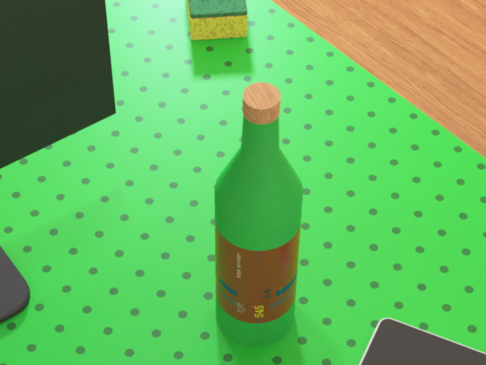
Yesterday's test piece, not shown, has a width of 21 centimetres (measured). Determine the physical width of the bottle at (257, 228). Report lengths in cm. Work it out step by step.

Distance ≈ 108.4 cm
Endpoints: (214, 214), (301, 214)
Apparent size = 301 - 214 = 87 px
Focal length ≈ 1260 px
Real size = distance × apparent size / focal length = 108.4 × 87 / 1260 = 7.5 cm
